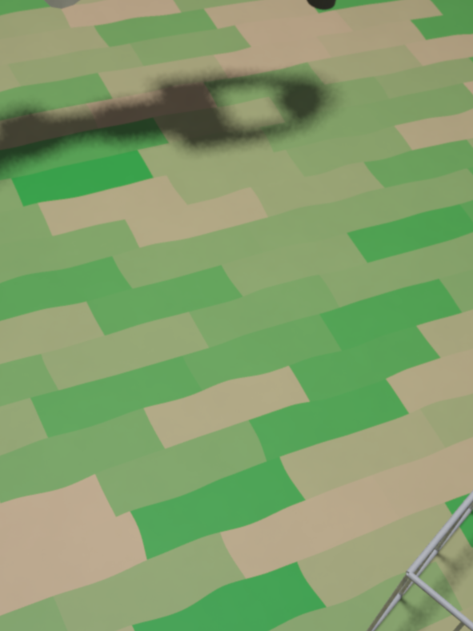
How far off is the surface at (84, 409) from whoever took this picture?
Around 890 mm
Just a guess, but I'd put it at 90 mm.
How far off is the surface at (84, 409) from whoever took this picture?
Around 890 mm
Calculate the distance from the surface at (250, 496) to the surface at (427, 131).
Around 539 mm
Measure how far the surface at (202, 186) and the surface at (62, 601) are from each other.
Around 471 mm
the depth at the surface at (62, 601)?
Around 782 mm
